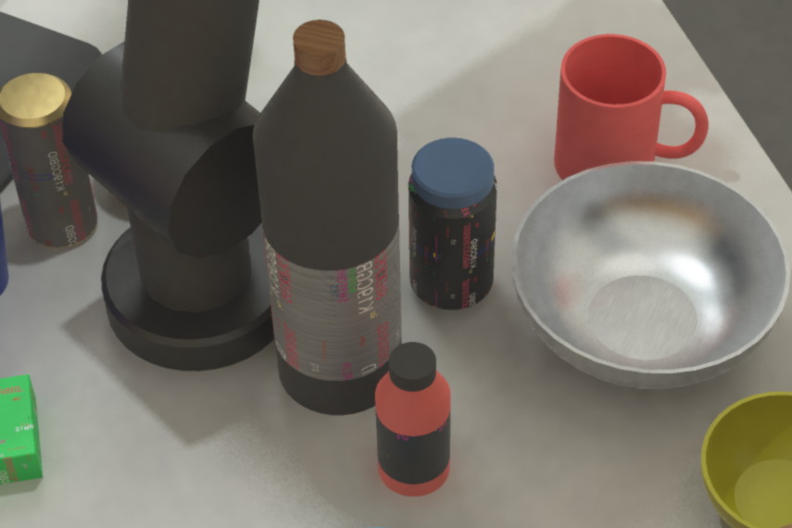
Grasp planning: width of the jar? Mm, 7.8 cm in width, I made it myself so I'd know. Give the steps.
True size ≈ 7.8 cm (given)
Answer: 7.8 cm
